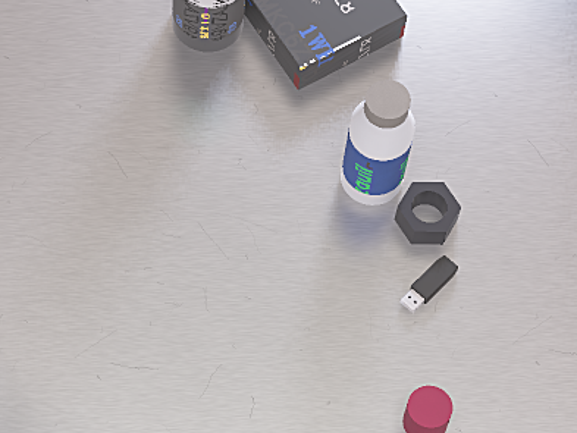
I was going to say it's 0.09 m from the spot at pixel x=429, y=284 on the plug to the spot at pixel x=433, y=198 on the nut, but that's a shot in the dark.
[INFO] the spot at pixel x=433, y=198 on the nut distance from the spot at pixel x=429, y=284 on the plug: 0.07 m.
